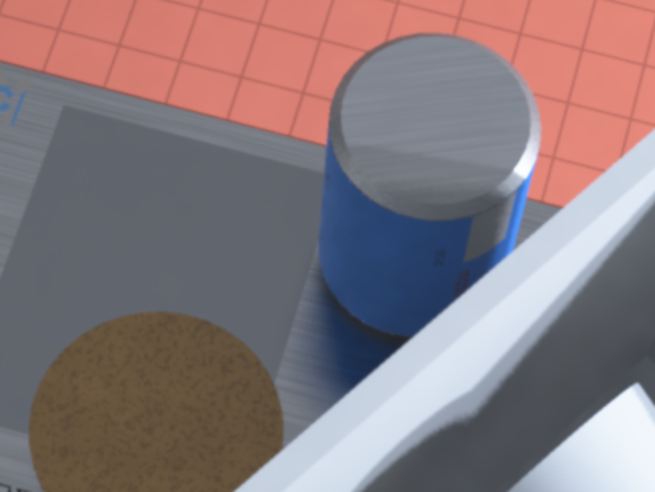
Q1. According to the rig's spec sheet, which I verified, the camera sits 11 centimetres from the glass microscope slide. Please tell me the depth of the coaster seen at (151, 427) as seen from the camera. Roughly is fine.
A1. 89 centimetres

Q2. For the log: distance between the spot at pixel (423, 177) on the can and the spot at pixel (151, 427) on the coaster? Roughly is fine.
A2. 15 centimetres

